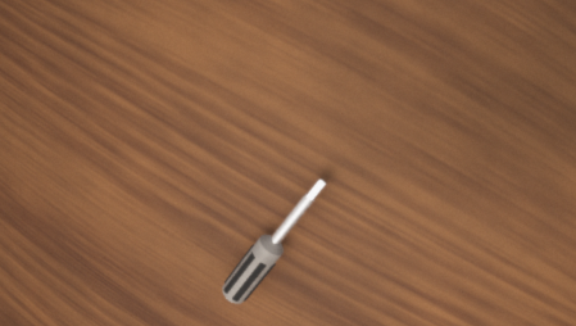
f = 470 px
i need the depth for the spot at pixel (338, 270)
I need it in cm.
20.8 centimeters.

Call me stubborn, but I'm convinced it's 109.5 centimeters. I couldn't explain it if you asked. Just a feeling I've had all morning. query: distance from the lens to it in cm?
20.8 centimeters.

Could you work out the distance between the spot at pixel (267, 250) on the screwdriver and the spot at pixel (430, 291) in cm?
7.6 centimeters.

